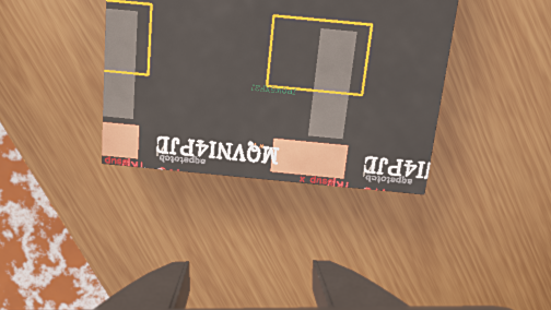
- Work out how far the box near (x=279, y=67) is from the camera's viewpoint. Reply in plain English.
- Measured from the camera, the box near (x=279, y=67) is 33.8 centimetres away.
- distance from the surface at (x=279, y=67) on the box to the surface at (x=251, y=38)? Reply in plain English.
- The surface at (x=279, y=67) on the box and the surface at (x=251, y=38) are 2.9 centimetres apart.
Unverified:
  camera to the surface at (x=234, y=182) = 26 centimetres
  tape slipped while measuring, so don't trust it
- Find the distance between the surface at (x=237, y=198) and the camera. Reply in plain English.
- Seen from the camera, the surface at (x=237, y=198) lies at a depth of 42.8 centimetres.
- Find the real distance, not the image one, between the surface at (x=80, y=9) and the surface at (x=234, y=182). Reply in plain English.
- The surface at (x=80, y=9) and the surface at (x=234, y=182) are 20.6 centimetres apart.
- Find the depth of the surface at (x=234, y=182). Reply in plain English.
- The depth of the surface at (x=234, y=182) is 42.5 centimetres.
